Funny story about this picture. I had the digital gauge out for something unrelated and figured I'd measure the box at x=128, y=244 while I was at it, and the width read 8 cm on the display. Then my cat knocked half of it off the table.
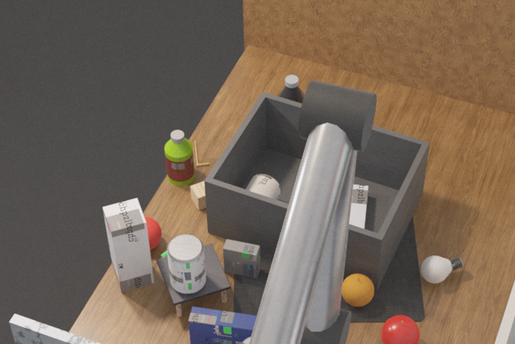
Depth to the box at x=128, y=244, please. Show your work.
Actual size = 8.0 cm (given)
Edges: (110, 248), (148, 241)
Size in pixels = √((148 - 110)² + (248 - 241)²) = 39 px
Focal length ≈ 1160 px
Distance from the camera = focal length × actual size / size in pixels = 1160 × 8.0 / 39 = 237.9 cm
